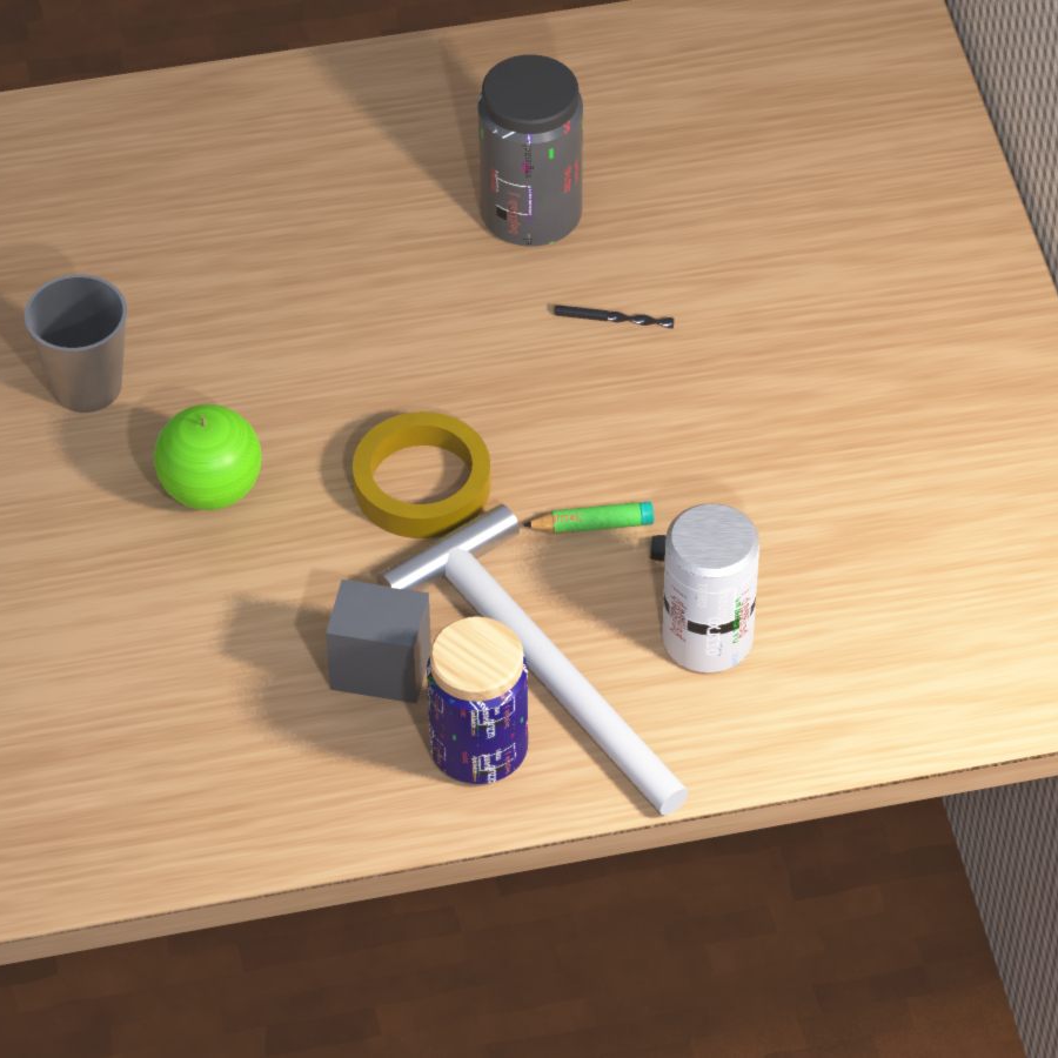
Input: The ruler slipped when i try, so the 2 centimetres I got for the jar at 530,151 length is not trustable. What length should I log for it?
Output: Roughly 15 centimetres
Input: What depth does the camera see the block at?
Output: Roughly 269 centimetres
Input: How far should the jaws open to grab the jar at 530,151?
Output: Roughly 8 centimetres
